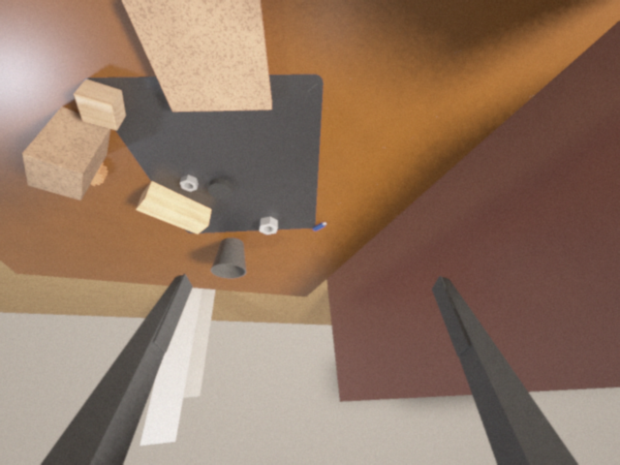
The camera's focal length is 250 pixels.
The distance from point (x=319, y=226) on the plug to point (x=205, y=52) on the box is 398 millimeters.
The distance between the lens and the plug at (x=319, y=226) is 607 millimeters.
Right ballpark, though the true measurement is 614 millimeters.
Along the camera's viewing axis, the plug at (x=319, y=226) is 614 millimeters out.
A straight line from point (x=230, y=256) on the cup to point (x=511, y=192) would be 607 millimeters long.
